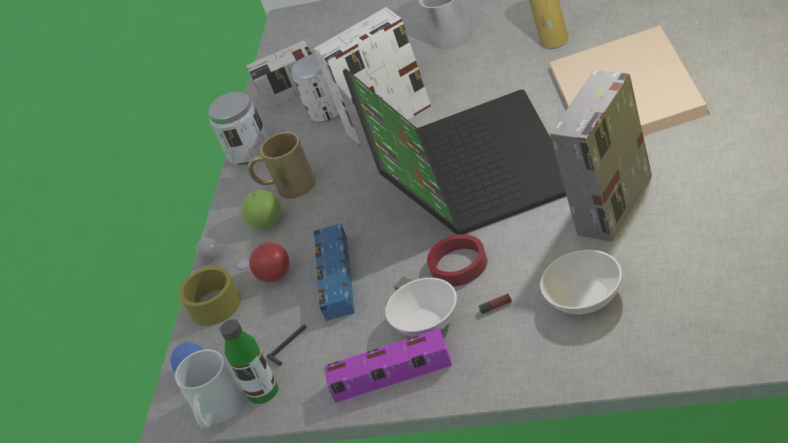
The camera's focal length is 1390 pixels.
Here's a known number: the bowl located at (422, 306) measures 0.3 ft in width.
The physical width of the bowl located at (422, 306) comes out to 0.3 ft.
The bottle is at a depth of 5.6 ft.
